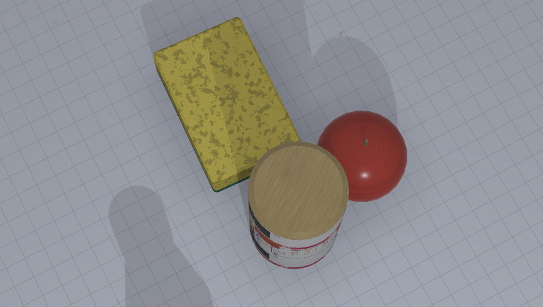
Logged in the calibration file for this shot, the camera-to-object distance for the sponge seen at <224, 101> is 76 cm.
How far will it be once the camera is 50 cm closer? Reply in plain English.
That comes to 26 cm.

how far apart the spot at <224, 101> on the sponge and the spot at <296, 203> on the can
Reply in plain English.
Between the spot at <224, 101> on the sponge and the spot at <296, 203> on the can, the distance is 13.1 cm.

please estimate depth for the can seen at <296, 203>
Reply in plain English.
The z-distance from the camera to the can seen at <296, 203> is 65.7 cm.

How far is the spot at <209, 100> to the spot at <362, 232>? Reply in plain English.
Straight-line distance, the spot at <209, 100> to the spot at <362, 232>: 14.1 cm.

